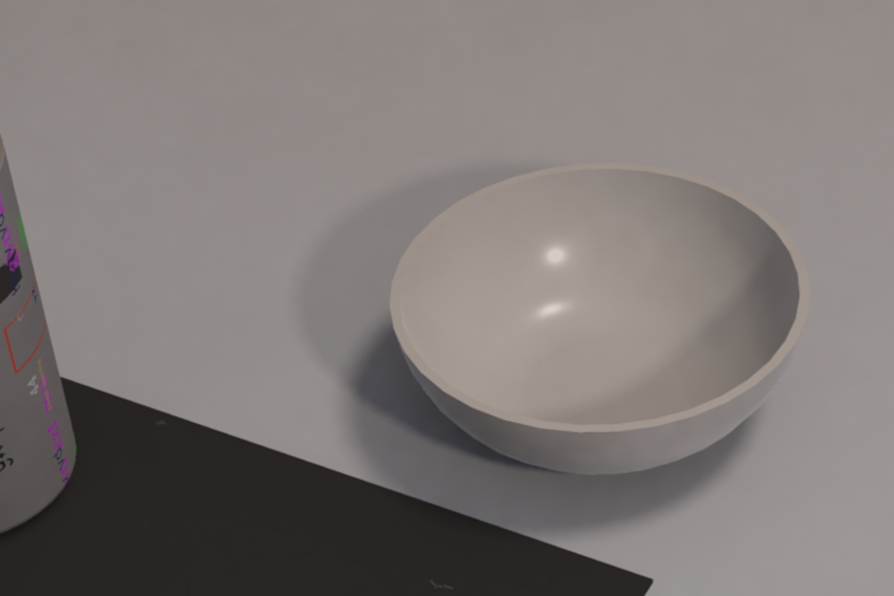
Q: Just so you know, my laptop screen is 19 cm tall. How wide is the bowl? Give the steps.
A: Distance from the camera ≈ 69.6 cm
Opposite edges: (392, 319), (805, 319)
Apparent span = 805 − 392 = 413 px
Focal length ≈ 2360 px
Real span = distance from the camera × apparent span ÷ focal length = 69.6 × 413 ÷ 2360 = 12.2 cm
